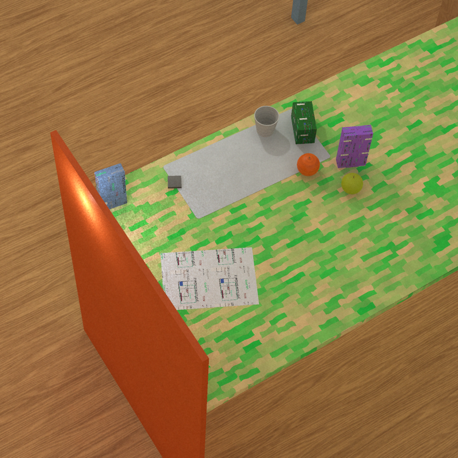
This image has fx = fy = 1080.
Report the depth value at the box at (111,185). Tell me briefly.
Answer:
Around 3.47 metres.
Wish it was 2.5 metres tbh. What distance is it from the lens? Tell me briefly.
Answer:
Around 3.47 metres.
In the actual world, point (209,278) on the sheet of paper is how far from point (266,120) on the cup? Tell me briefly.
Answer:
Estimated: 0.65 metres.
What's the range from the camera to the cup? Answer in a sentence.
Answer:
The camera is 3.77 metres from the cup.
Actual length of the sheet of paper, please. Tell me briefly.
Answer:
Estimated 0.29 metres.
